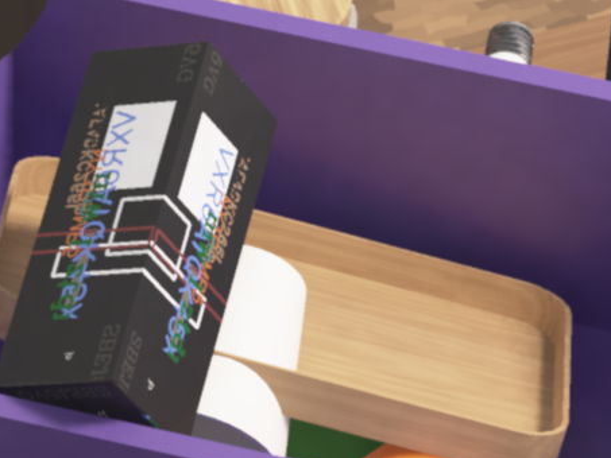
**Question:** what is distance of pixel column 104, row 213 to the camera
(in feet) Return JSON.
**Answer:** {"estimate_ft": 7.9}

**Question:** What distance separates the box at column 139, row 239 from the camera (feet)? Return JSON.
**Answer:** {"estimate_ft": 7.9}

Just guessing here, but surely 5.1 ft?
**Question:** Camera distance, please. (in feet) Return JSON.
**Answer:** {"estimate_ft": 7.9}

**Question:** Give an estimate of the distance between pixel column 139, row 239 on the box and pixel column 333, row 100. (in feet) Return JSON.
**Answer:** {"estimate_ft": 0.7}

